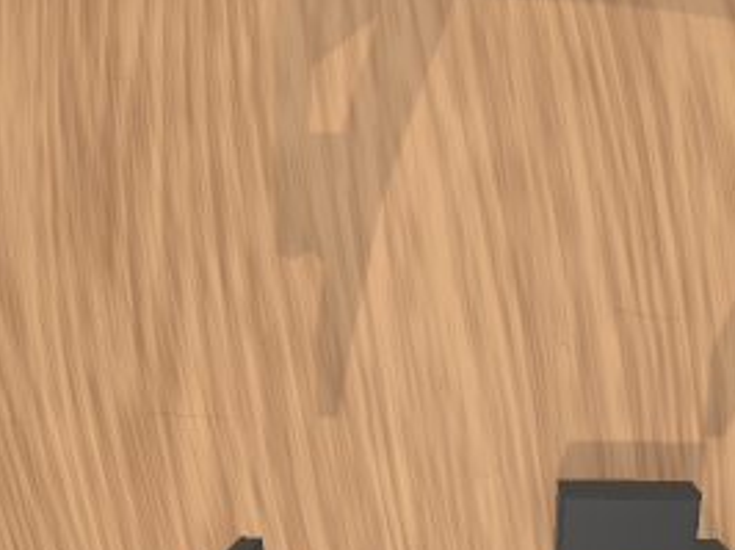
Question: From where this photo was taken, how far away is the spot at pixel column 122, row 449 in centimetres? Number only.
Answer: 21.5

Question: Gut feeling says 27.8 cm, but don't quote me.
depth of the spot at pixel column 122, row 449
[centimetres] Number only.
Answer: 21.5

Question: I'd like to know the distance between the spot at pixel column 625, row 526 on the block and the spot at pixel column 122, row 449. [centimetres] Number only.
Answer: 15.7

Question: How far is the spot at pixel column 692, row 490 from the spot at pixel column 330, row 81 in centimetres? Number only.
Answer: 15.5

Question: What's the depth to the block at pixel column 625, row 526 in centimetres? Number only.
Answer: 16.7

